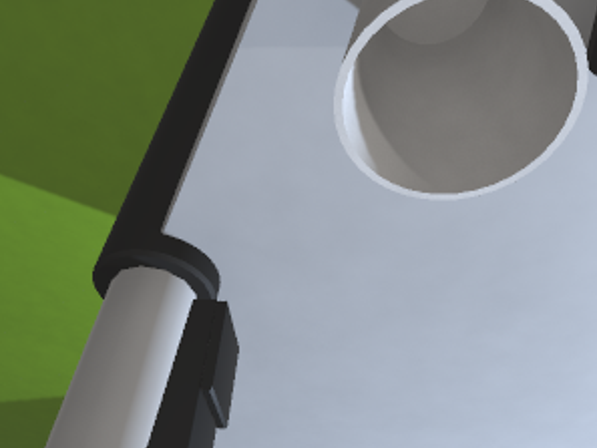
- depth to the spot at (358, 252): 37.2 centimetres
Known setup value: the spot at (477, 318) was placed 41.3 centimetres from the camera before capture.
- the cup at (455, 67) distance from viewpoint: 24.5 centimetres
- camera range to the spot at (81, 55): 108.8 centimetres
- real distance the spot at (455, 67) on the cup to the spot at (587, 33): 6.9 centimetres
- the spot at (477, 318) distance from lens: 41.3 centimetres
